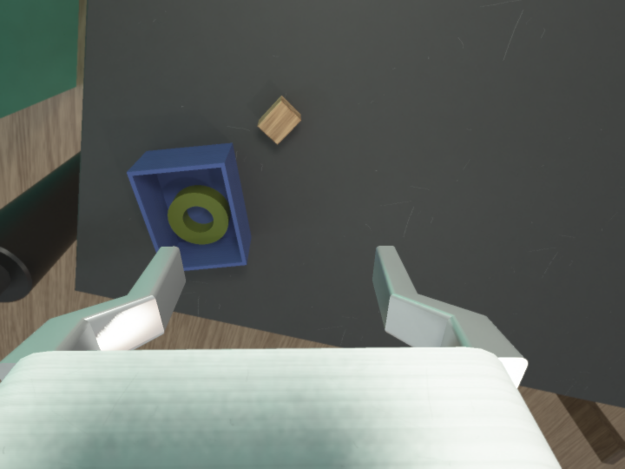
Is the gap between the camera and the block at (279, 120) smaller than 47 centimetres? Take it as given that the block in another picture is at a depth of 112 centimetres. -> Yes
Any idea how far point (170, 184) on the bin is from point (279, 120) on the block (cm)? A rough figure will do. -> Taking depth into account, point (170, 184) on the bin and point (279, 120) on the block are 14 centimetres apart.
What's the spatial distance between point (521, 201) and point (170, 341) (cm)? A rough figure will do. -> The direct distance between point (521, 201) and point (170, 341) works out to 149 centimetres.
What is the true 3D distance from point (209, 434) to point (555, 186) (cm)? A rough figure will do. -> In the real scene, point (209, 434) and point (555, 186) are separated by 47 centimetres, point to point.
